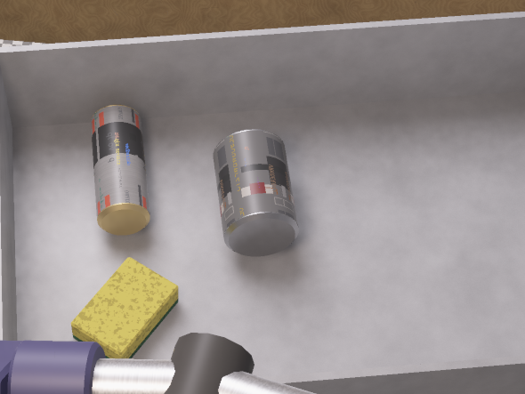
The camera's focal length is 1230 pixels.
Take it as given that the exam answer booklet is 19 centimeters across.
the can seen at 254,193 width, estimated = 7 centimeters
